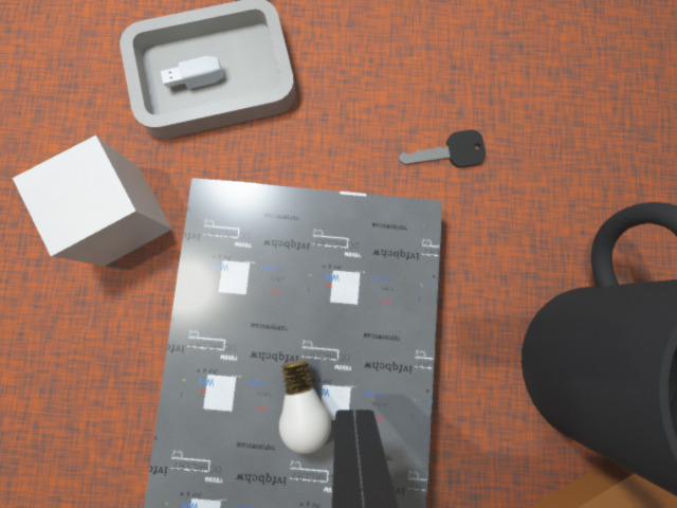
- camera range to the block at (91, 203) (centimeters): 19.2
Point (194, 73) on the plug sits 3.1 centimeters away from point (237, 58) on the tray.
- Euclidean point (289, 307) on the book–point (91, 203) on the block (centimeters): 10.8
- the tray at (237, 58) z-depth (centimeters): 24.6
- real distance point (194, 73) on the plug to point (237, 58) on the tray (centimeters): 3.1
